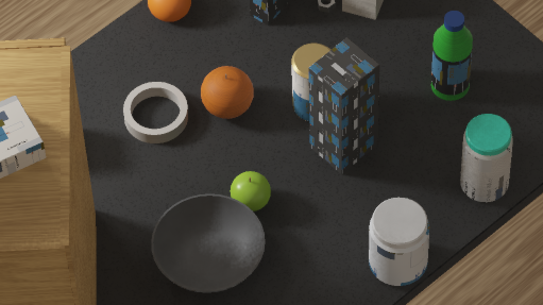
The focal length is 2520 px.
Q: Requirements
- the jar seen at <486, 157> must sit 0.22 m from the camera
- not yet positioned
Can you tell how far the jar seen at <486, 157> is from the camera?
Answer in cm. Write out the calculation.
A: True span ≈ 6.9 cm
Endpoints: (462, 155), (510, 160)
Apparent span = √((510 − 462)² + (160 − 155)²) = 48 px
Depth = focal length × true span ÷ apparent span = 2520 × 6.9 ÷ 48 = 362.2 cm
